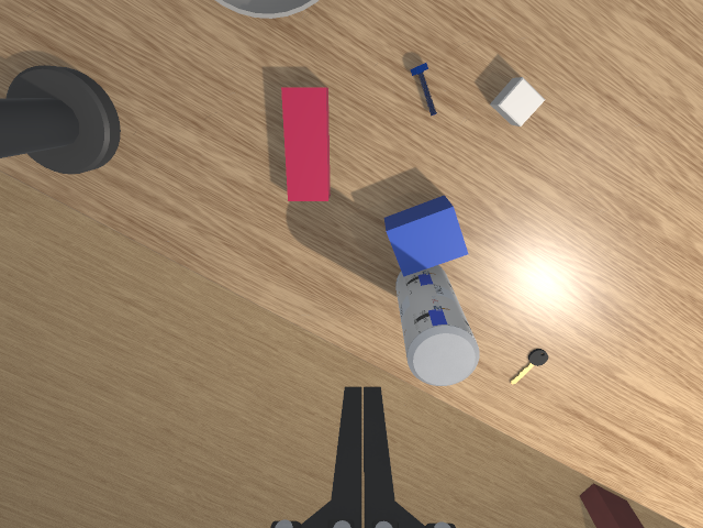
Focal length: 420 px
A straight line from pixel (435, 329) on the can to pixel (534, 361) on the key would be 8.6 in long.
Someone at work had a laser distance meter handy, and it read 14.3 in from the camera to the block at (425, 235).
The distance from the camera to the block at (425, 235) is 14.3 in.
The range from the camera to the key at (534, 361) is 17.9 in.
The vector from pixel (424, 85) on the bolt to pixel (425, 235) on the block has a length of 4.9 in.
